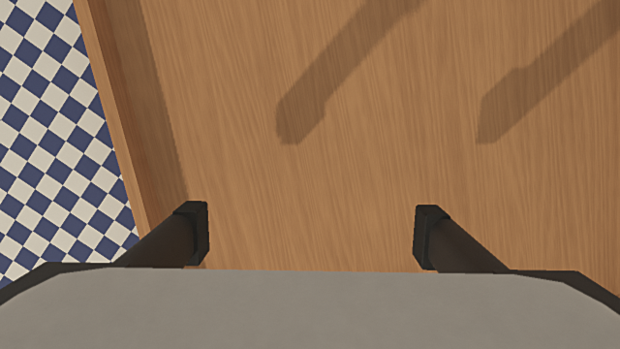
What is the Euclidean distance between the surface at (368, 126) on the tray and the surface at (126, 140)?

0.118 m

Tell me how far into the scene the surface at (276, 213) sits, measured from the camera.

0.193 m

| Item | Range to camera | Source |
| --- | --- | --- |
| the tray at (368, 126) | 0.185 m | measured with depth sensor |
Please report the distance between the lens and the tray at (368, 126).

0.185 m

